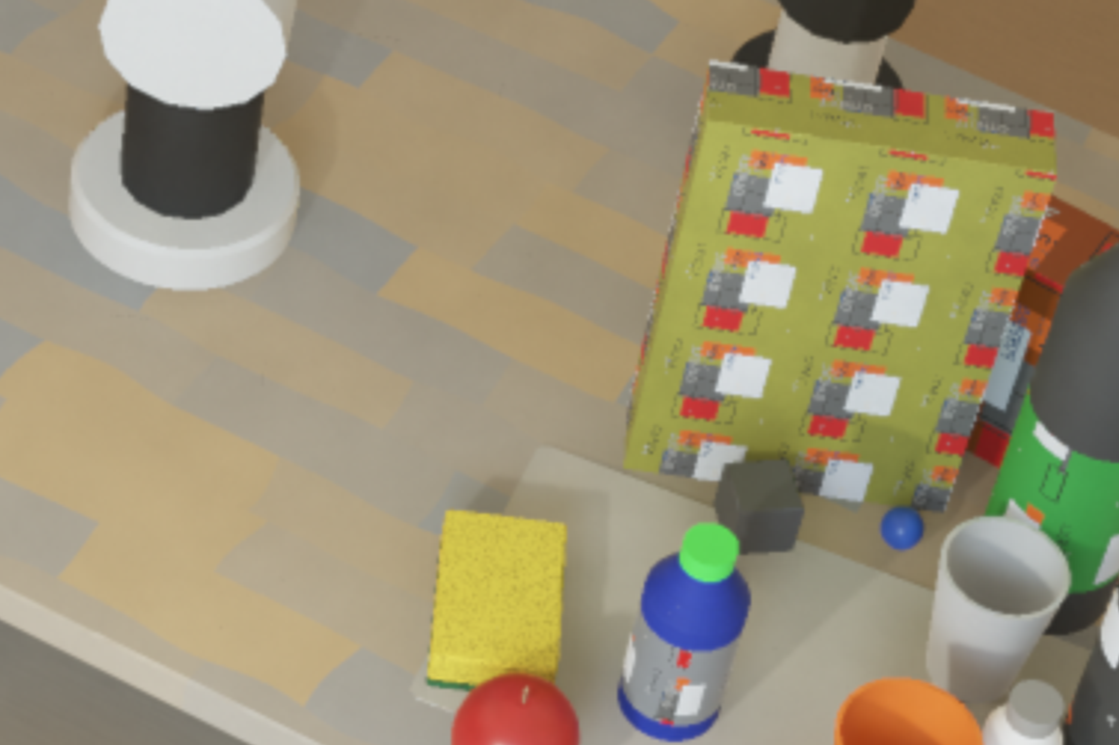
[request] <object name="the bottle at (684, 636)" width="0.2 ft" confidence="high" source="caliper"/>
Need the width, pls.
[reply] 0.2 ft
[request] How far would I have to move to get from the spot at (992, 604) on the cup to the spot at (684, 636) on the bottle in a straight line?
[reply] 0.8 ft
